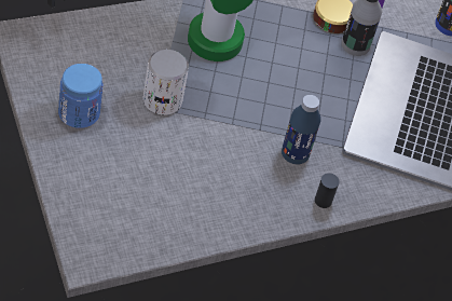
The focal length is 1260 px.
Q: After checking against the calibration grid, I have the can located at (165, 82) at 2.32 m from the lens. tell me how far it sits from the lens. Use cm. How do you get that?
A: Distance from the camera = 232.0 cm, as given
Answer: 232.0 cm
